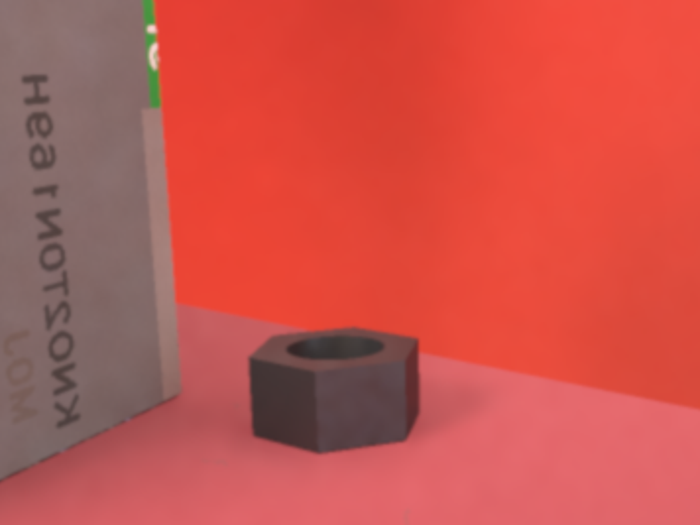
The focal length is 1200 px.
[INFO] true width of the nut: 2.7 cm
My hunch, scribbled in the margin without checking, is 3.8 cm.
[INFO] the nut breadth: 2.7 cm
